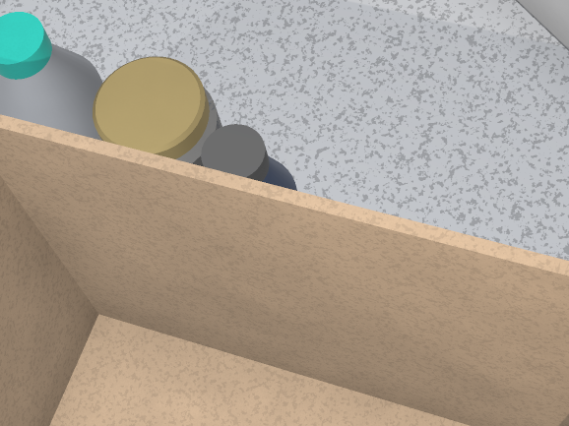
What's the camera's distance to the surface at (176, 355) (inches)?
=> 27 inches
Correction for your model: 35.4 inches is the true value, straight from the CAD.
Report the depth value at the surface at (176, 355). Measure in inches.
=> 35.4 inches
